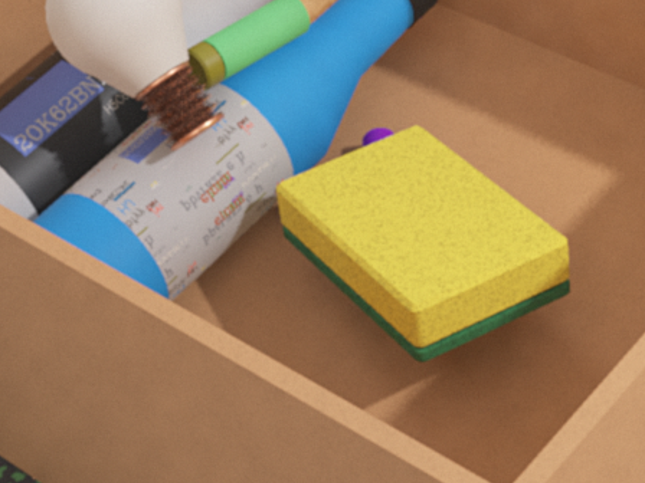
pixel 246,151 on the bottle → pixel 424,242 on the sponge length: 0.094 m
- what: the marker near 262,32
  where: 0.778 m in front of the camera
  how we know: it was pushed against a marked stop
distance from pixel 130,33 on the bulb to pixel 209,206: 0.077 m
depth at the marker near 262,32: 0.778 m
